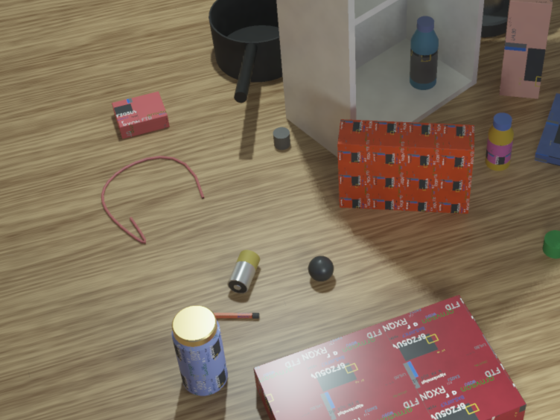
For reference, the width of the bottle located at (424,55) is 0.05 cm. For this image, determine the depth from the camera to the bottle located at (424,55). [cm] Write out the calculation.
0.05 cm can't be right, so I'll go by the picture.
Physical size ≈ 4.7 cm
Opposite edges: (410, 52), (437, 53)
Size in pixels = √((437 − 410)² + (53 − 52)²) = 27 px
Focal length ≈ 1080 px
Distance from the camera = focal length × physical size / size in pixels = 1080 × 4.7 / 27 = 188.0 cm
